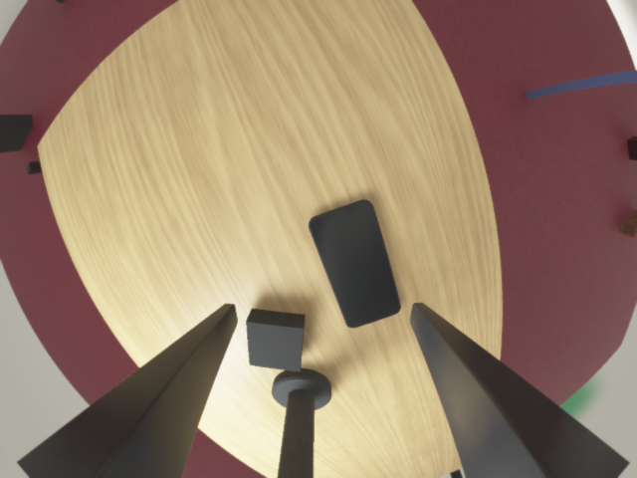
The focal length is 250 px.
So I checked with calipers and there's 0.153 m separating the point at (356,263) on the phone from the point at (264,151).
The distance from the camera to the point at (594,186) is 1.097 m.
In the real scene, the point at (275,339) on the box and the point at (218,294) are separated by 0.09 m, point to point.
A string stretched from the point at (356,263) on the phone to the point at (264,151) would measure 0.153 m.
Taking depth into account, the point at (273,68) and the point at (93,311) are 2.381 m apart.
